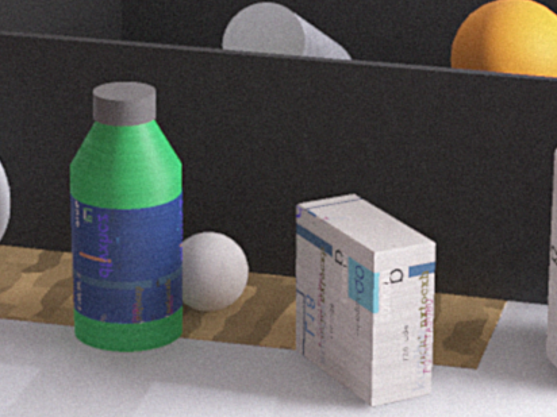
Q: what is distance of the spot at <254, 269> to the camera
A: 125.6 cm
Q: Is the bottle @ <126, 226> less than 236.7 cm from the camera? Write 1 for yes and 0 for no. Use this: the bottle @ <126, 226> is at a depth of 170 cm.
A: 1
